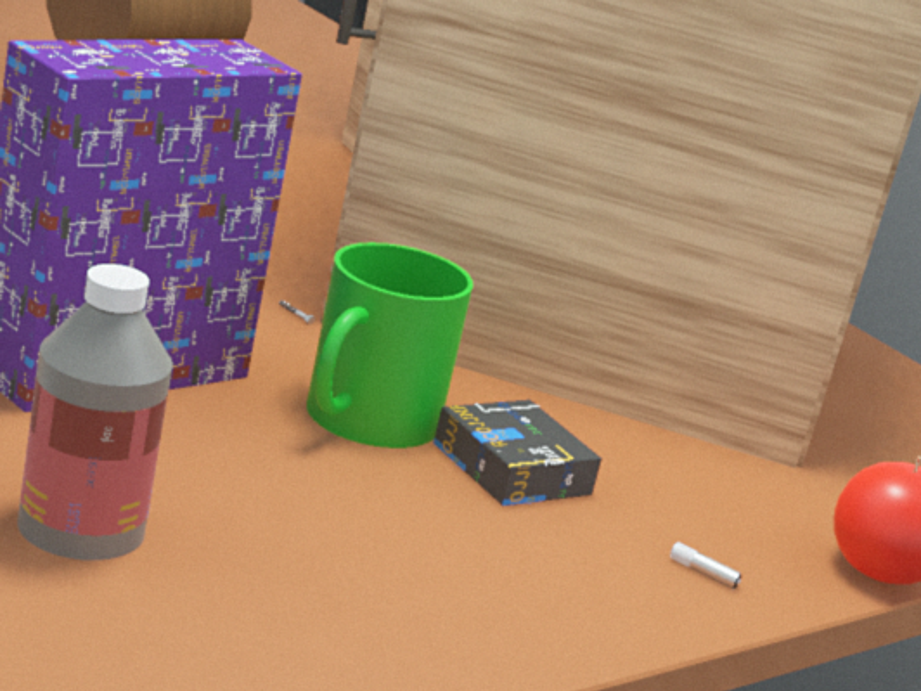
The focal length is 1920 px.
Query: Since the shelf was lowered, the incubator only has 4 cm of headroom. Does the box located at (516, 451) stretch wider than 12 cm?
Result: No
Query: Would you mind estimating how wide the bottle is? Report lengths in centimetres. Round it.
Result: Approx. 6 cm
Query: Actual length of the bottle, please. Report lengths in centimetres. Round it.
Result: Approx. 15 cm
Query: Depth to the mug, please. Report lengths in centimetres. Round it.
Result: Approx. 117 cm
